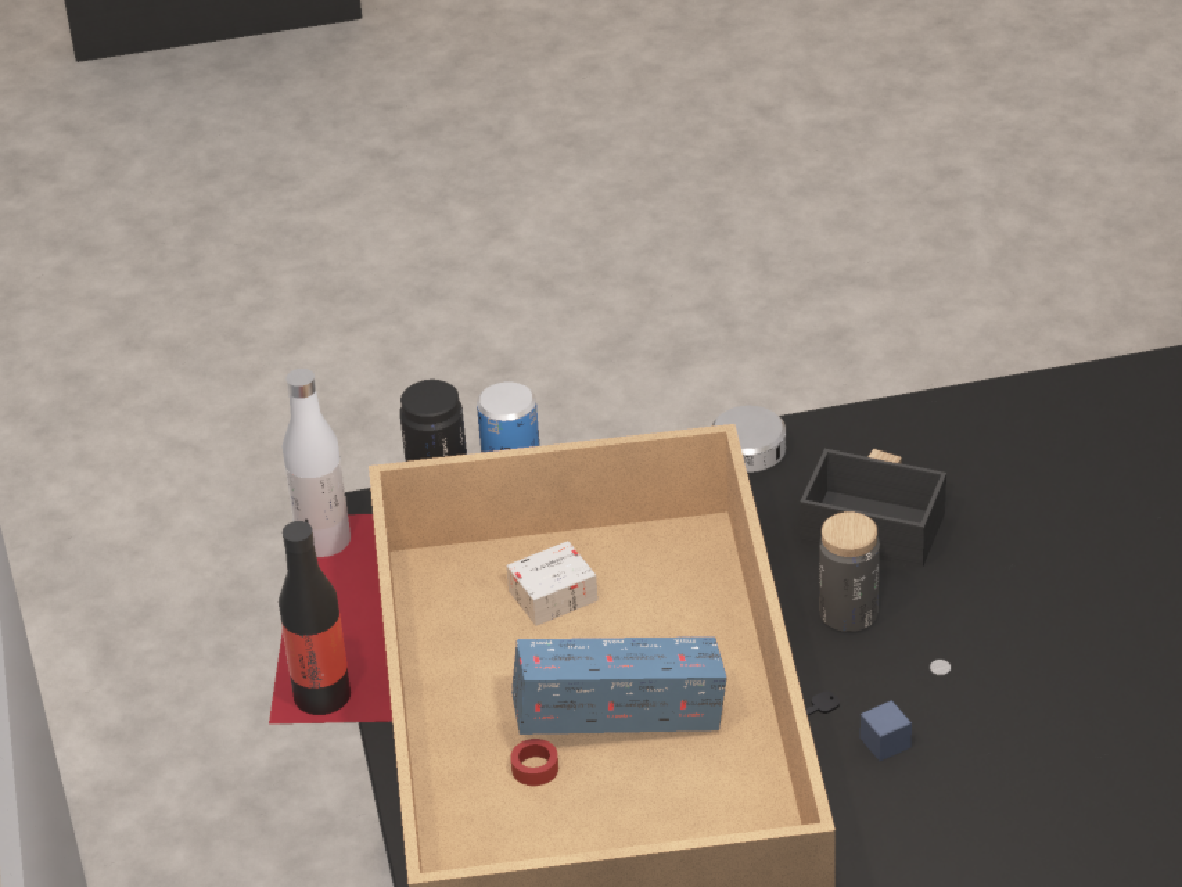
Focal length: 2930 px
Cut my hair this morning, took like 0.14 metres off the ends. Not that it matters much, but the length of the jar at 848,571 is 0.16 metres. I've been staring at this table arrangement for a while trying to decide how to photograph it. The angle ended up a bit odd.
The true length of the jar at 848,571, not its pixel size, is 0.16 metres.
